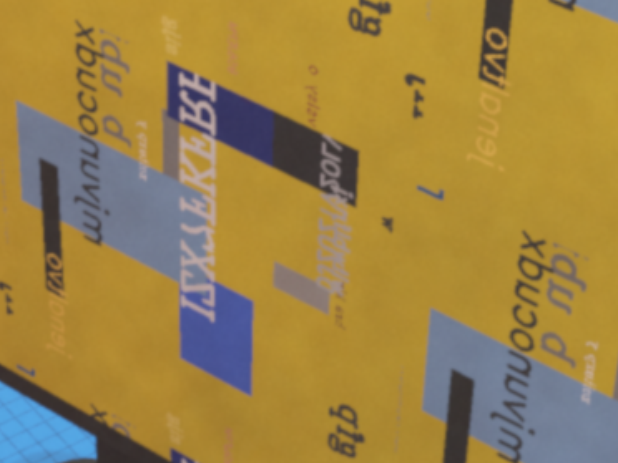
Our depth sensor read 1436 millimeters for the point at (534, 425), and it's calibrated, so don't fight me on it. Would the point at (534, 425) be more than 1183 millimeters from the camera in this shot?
yes

